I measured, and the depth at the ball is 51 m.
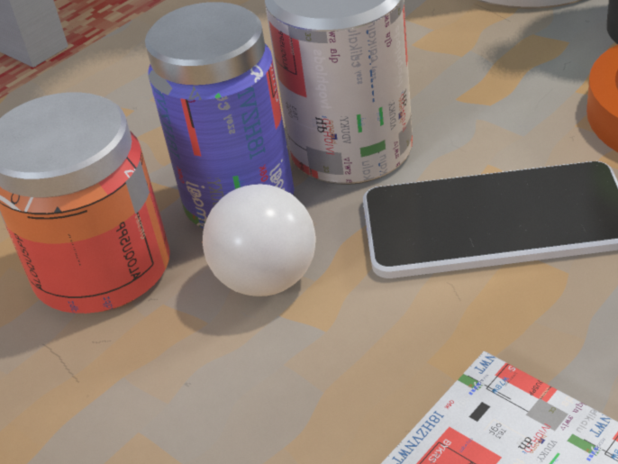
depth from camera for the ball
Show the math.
51 m can't be right, so I'll go by the picture.
True size: about 5.5 cm
Edge pixels: (219, 279), (298, 200)
Apparent size = sqrt((298 - 219)^2 + (279 - 200)^2) = 112 px
Focal length: about 1030 px
Depth = focal length * true size / apparent size = 1030 * 5.5 / 112 = 50.6 cm
